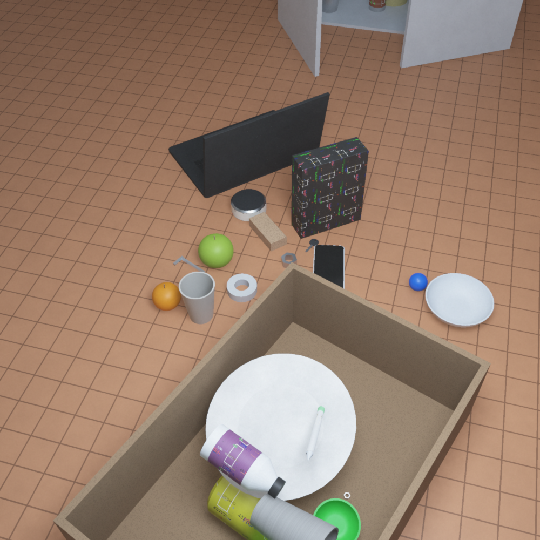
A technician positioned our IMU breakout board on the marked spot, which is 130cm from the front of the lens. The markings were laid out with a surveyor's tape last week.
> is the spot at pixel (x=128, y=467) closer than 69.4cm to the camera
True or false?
False
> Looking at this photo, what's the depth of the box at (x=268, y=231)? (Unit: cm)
150.4cm
